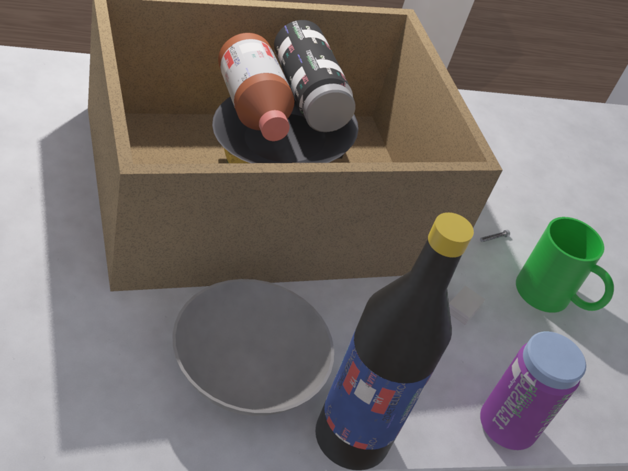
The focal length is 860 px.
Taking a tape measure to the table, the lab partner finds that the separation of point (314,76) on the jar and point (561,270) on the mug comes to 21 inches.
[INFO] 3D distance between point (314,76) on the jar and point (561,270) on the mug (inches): 21
